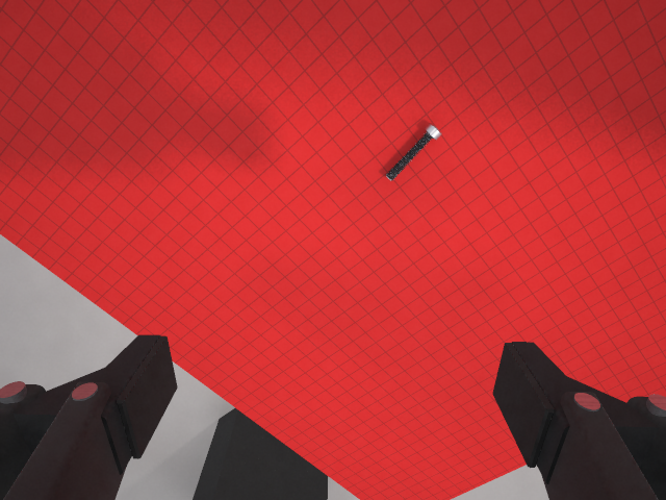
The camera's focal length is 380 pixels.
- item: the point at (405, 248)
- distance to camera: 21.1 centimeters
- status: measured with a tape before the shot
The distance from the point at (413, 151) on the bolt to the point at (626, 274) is 14.5 centimeters.
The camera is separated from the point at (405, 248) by 21.1 centimeters.
